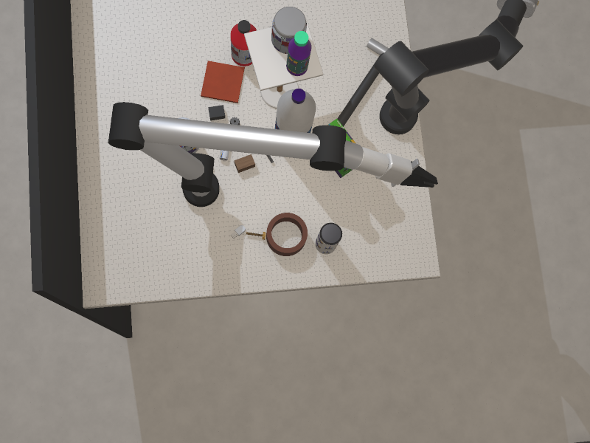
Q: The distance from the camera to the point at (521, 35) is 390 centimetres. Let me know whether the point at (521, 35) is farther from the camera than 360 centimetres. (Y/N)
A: Y
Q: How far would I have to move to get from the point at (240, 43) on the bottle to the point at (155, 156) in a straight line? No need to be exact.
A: Roughly 56 centimetres
